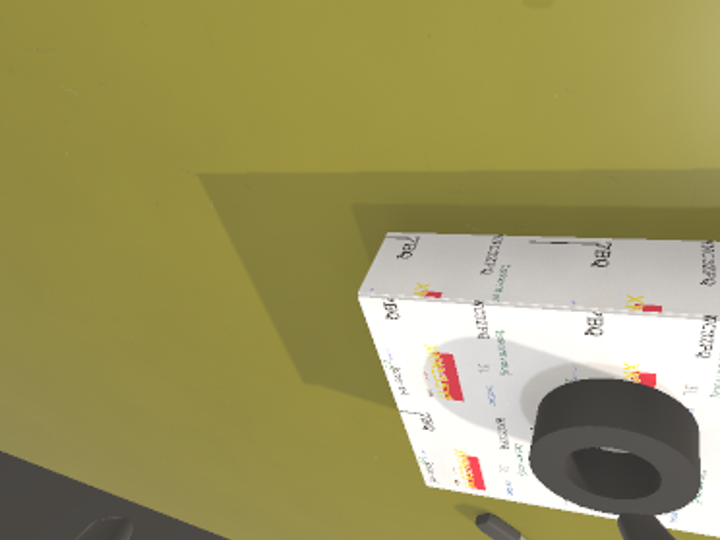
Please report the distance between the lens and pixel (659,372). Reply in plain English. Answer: Roughly 19.1 centimeters from the viewpoint.
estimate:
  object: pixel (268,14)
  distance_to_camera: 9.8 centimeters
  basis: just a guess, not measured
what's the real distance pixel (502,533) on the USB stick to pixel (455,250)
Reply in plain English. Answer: Approximately 21.9 centimeters.
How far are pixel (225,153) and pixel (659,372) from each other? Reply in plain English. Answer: 16.9 centimeters or so.
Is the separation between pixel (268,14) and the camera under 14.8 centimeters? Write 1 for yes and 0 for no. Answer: 0
